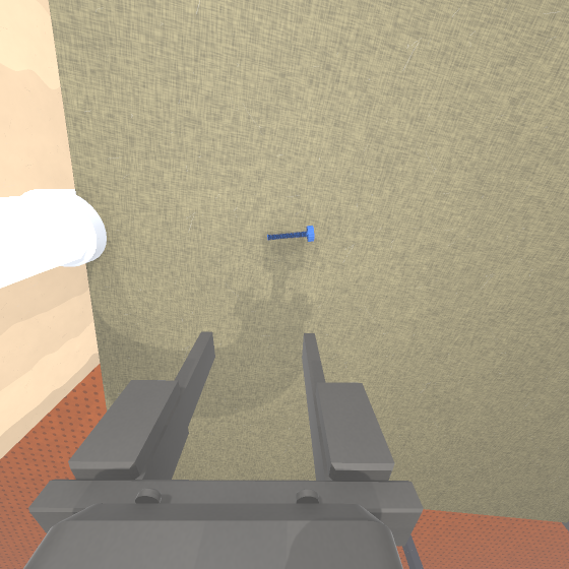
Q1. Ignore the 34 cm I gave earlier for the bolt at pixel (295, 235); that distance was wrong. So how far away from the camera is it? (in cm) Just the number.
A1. 27.9

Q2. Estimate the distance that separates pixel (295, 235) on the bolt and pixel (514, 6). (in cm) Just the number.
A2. 28.9

